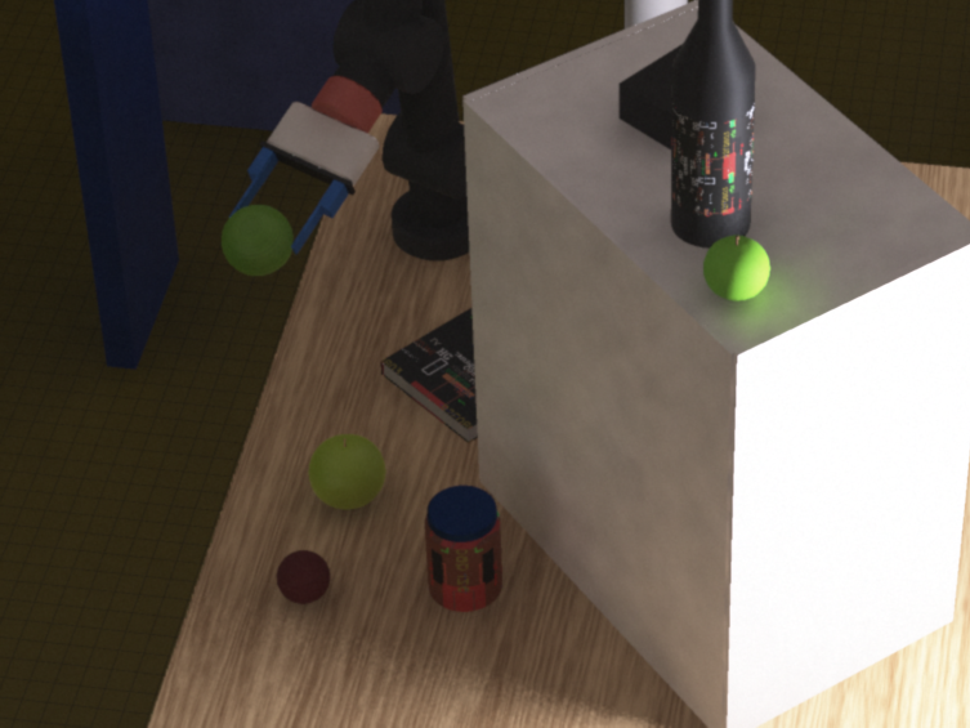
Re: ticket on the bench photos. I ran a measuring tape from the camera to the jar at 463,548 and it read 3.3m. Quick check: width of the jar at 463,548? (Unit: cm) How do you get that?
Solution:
Distance from the camera = 330.0 cm (your figure)
Edge pixels: (427, 550), (500, 547)
Size in the image = sqrt((500 - 427)^2 + (550 - 547)^2) = 73 px
Focal length: about 3190 px
Actual size = distance from the camera * size in the image / focal length = 330.0 * 73 / 3190 = 7.6 cm
